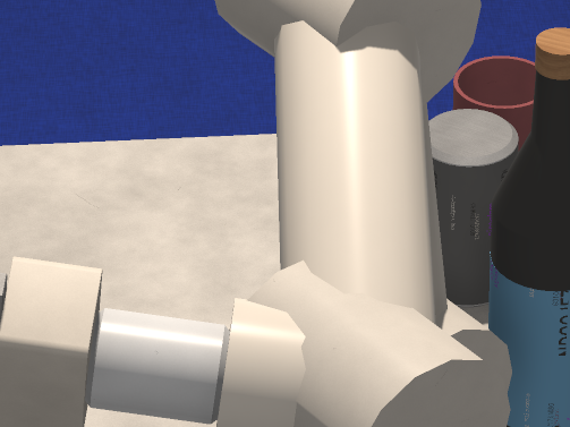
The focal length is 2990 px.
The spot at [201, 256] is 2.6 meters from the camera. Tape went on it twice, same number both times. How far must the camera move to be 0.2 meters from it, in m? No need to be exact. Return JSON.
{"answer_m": 2.4}

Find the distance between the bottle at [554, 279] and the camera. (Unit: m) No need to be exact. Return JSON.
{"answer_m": 2.2}

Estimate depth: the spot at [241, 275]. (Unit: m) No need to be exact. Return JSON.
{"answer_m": 2.6}

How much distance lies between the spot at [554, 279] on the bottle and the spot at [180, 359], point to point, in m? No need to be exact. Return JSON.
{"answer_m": 0.5}

